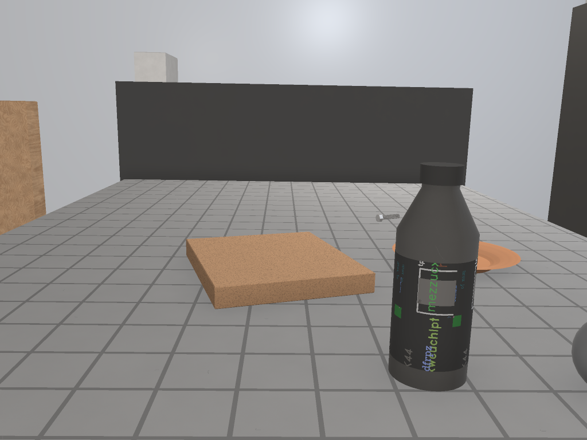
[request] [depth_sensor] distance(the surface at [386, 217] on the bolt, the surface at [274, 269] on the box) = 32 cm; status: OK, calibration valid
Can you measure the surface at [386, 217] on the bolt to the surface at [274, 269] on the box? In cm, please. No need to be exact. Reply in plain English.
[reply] Straight line: 32 cm.
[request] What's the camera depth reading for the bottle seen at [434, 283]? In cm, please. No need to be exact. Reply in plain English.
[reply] 27 cm from the camera.
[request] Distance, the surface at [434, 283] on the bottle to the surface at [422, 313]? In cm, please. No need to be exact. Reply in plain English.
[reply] It comes to 2 cm.
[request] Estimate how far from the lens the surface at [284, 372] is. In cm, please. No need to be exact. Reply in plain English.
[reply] Depth: 30 cm.
